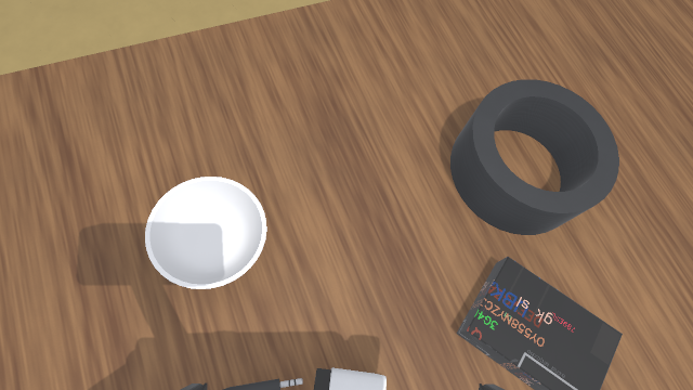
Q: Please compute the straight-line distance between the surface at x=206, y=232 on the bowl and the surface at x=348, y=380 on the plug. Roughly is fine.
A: Straight line: 14 centimeters.
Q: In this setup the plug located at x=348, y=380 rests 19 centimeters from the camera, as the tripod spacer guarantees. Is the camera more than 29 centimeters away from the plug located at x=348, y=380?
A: nope
